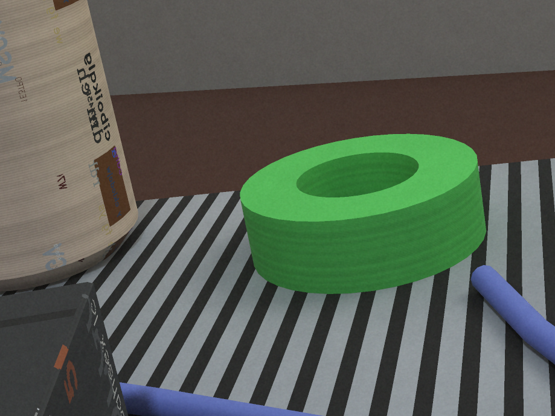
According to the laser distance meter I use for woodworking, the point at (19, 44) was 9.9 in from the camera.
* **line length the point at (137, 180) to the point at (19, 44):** 91 in
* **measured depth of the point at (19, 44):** 9.9 in
